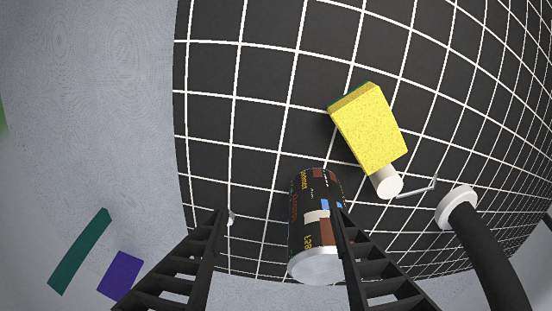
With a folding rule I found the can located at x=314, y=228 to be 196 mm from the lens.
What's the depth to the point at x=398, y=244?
375 mm
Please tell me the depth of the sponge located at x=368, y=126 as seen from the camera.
221 mm
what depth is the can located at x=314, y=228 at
196 mm
